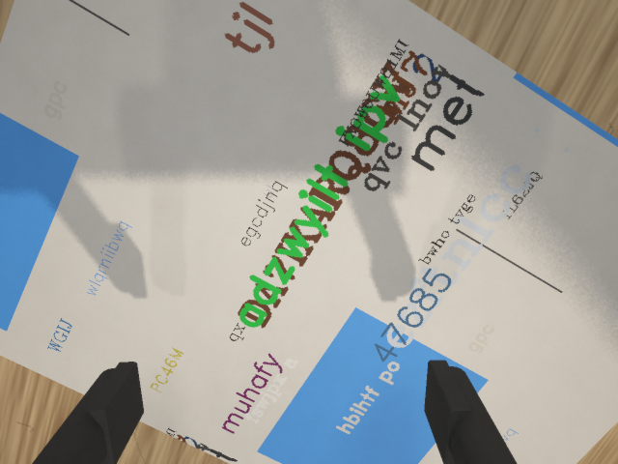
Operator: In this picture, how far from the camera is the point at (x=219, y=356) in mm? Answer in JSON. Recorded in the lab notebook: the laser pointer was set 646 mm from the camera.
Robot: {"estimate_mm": 192}
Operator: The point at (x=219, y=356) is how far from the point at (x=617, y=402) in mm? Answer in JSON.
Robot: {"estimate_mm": 179}
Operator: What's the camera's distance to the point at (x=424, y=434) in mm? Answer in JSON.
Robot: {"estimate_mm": 202}
